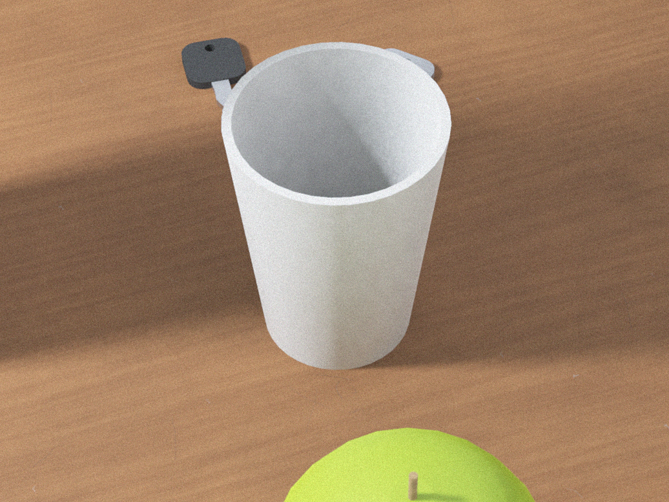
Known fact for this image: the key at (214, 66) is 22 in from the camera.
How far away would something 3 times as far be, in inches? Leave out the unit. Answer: 66
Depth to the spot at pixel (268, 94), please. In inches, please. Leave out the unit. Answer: 18.5
